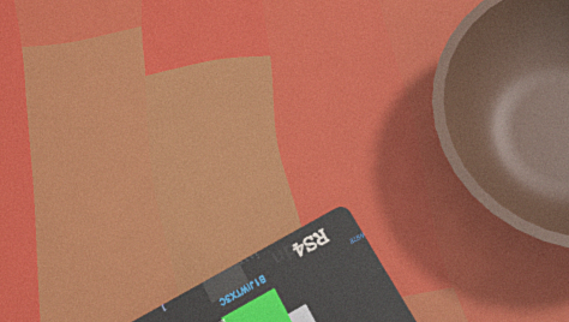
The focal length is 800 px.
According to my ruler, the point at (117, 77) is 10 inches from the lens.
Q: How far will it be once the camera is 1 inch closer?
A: 9 inches
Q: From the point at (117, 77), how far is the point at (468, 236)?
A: 5 inches
